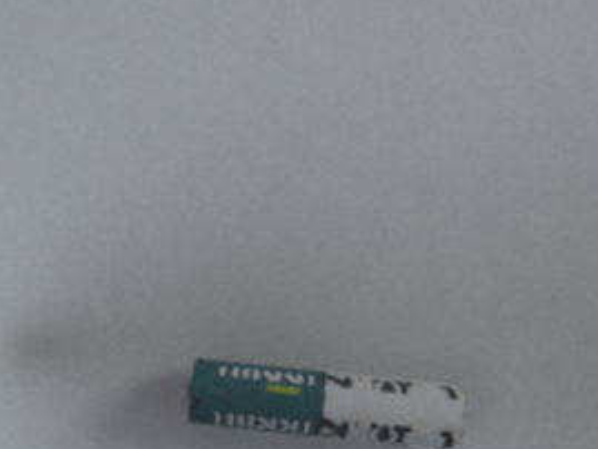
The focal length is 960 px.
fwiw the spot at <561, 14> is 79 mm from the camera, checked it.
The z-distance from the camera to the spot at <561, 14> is 79 mm.
